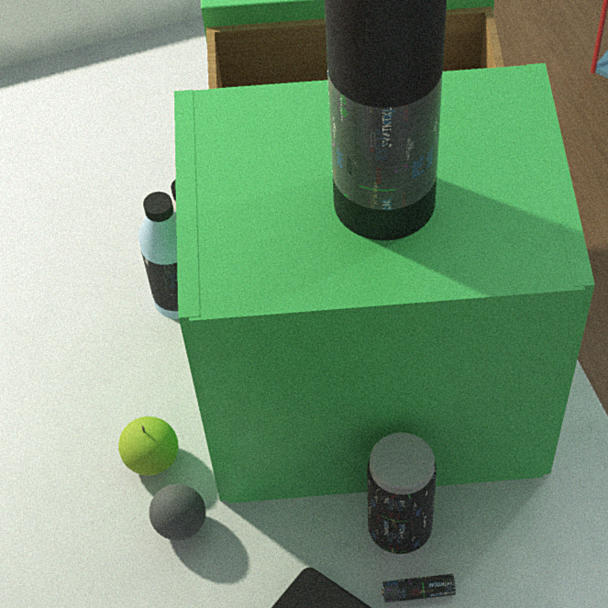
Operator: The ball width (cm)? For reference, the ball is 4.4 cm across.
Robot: 4.4 cm
